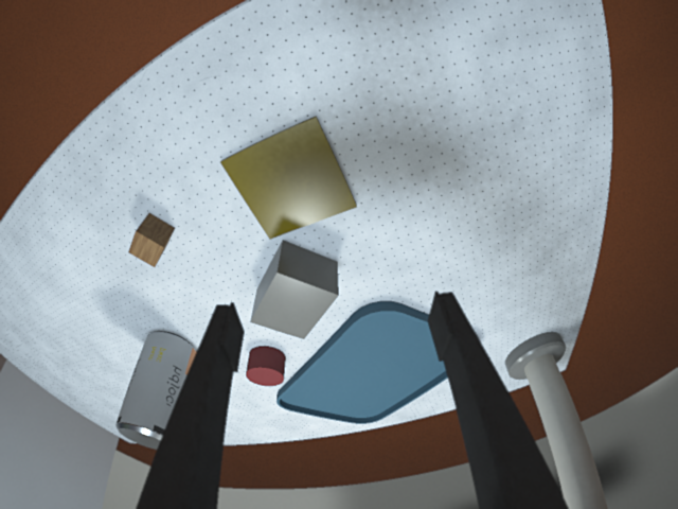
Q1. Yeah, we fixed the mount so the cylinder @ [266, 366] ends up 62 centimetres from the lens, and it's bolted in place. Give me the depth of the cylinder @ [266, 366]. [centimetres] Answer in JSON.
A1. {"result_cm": 62}

